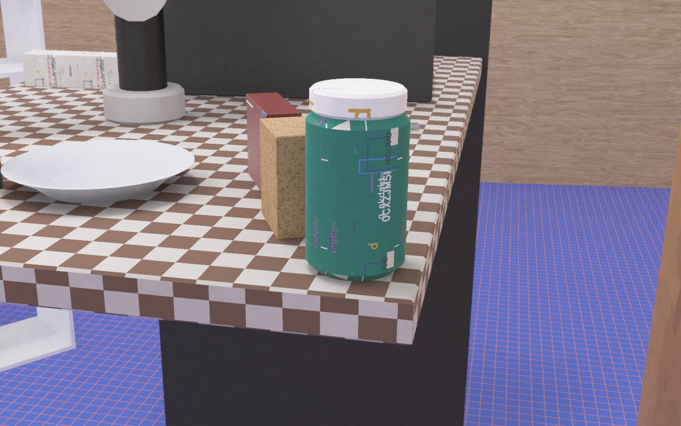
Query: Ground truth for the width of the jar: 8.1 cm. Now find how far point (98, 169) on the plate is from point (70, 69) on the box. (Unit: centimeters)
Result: 56.9
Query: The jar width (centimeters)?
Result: 8.1
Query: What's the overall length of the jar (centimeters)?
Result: 16.2
